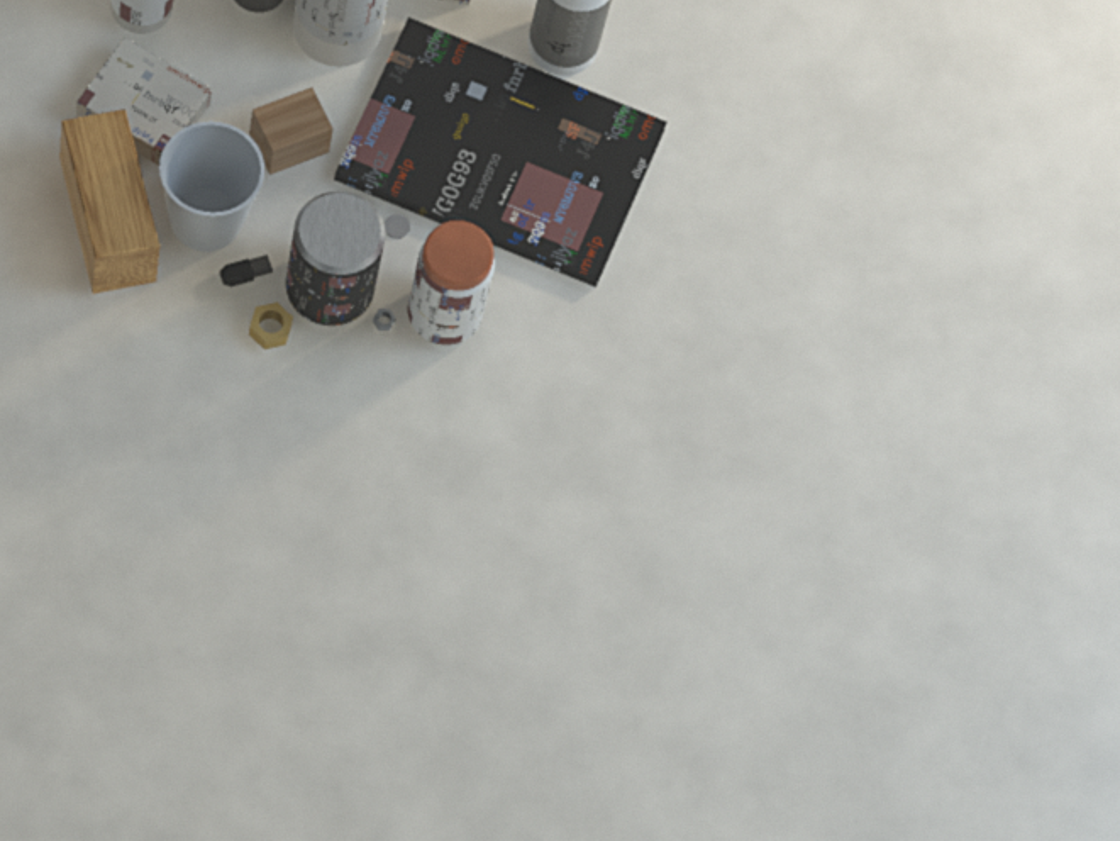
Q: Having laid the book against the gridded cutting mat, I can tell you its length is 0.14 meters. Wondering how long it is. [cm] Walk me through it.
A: True size ≈ 14.0 cm, as given
So the length is 14.0 cm.
